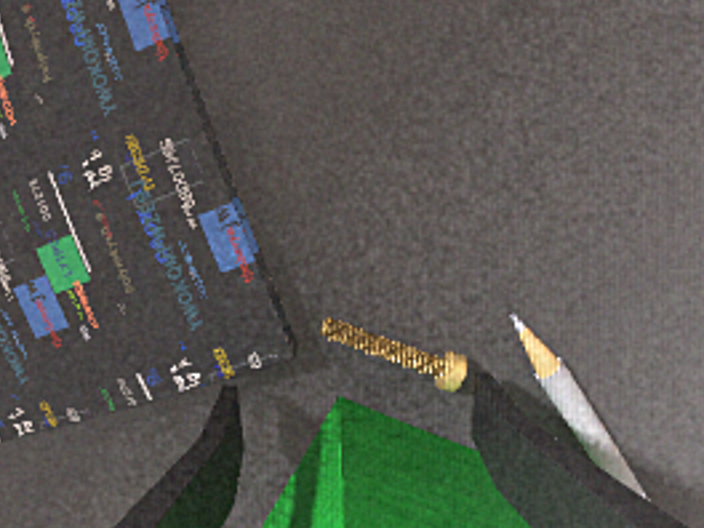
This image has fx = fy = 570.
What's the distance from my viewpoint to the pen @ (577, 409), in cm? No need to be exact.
The range from the camera to the pen @ (577, 409) is 16cm.
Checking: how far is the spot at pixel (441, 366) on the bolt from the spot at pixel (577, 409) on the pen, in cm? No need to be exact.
Going straight from the spot at pixel (441, 366) on the bolt to the spot at pixel (577, 409) on the pen covers 5cm.
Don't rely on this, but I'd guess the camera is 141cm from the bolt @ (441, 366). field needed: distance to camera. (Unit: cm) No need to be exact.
Relative to the camera, the bolt @ (441, 366) sits at a depth of 16cm.
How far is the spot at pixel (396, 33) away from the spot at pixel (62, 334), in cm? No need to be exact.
In the real scene, the spot at pixel (396, 33) and the spot at pixel (62, 334) are separated by 13cm, point to point.
